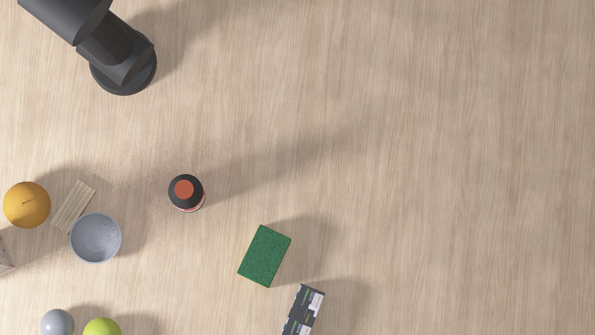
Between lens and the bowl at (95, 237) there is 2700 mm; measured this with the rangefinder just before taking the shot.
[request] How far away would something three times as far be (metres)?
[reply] 8.1 meters
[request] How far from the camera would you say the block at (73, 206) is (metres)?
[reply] 2.69 meters
